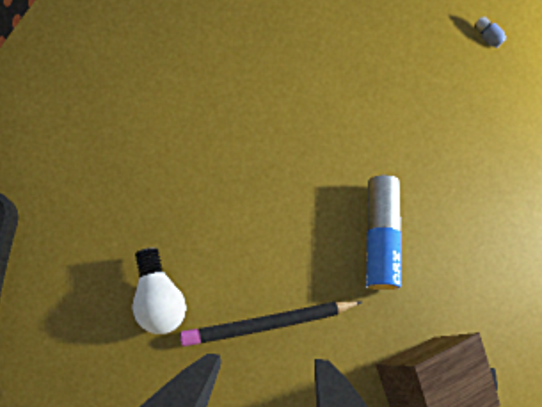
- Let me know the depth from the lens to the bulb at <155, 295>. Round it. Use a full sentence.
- The distance from the camera to the bulb at <155, 295> is 18cm.
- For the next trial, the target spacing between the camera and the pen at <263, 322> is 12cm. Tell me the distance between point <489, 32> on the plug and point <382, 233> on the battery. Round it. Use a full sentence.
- The Euclidean distance from point <489, 32> on the plug to point <382, 233> on the battery measures 28cm.
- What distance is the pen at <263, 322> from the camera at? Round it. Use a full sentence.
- The camera sees the pen at <263, 322> at a depth of 21cm.
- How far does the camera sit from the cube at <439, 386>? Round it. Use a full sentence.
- The distance from the camera to the cube at <439, 386> is 17cm.
